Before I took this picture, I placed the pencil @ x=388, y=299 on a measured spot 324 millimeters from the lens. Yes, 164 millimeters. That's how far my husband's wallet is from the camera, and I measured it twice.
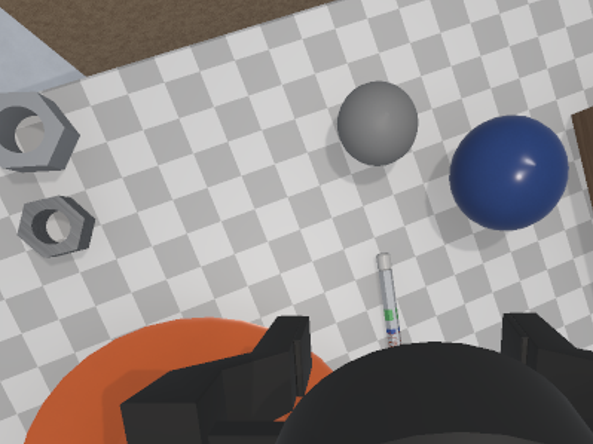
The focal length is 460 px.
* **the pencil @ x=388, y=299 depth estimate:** 324 millimeters
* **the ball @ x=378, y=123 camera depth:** 283 millimeters
